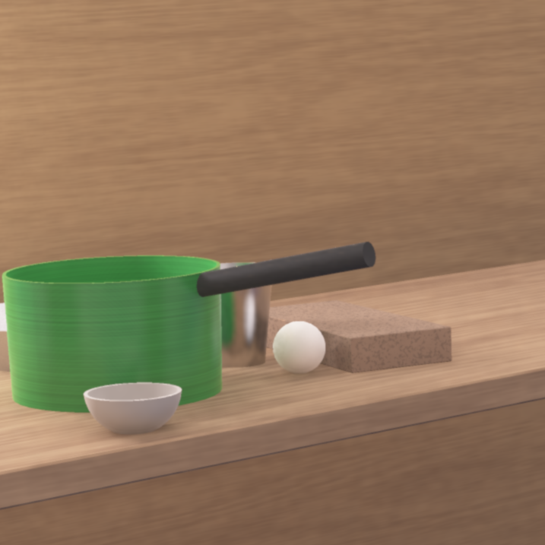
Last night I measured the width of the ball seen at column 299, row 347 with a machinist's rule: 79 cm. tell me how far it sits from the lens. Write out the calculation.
79 cm can't be right, so I'll go by the picture.
True span ~ 4.8 cm
Endpoints: (273, 347), (324, 347)
Span in the image = 324 - 273 = 51 px
Focal length ~ 2010 px
Distance from the camera = focal length * true span / span in the image = 2010 * 4.8 / 51 = 189.2 cm
